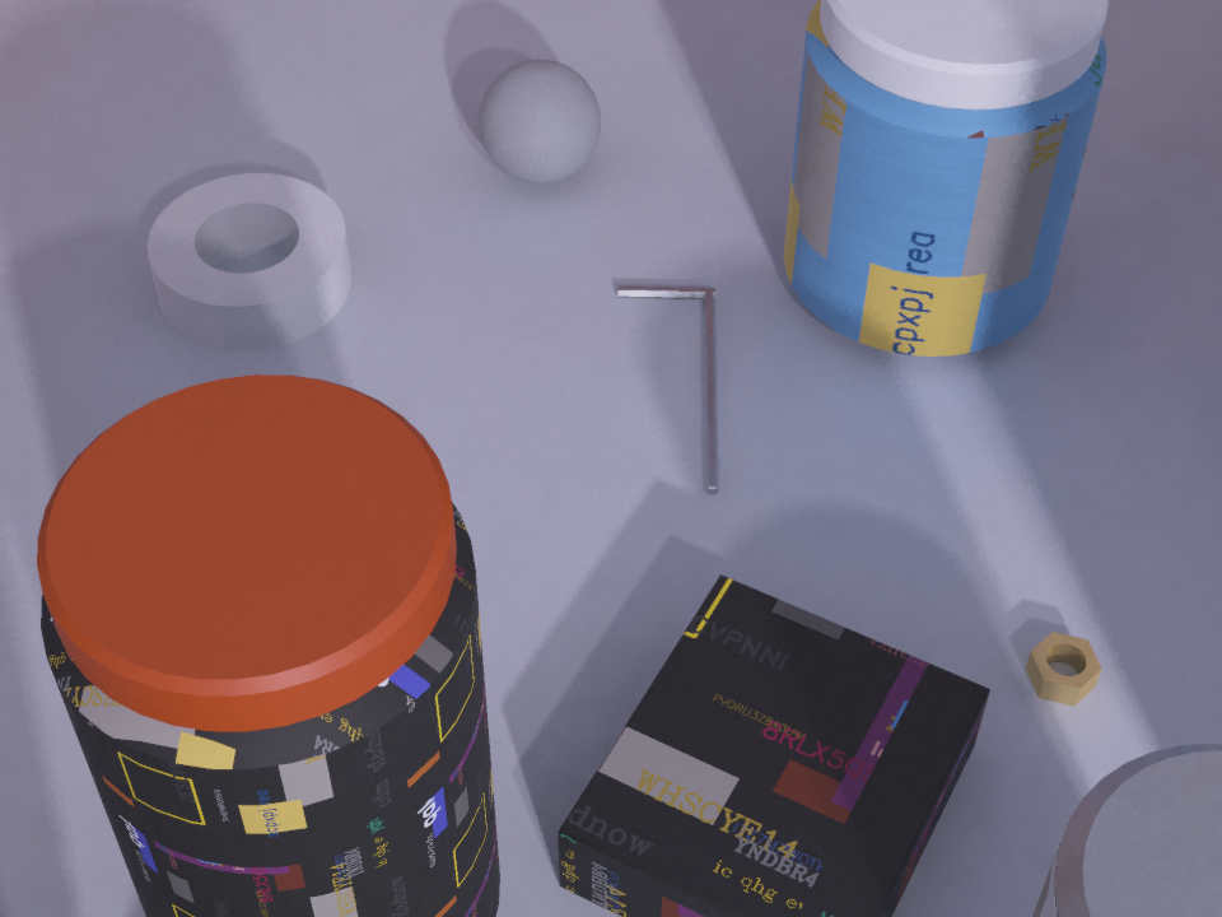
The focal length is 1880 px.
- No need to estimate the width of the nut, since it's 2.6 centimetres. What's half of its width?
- That would be 1.3 centimetres.
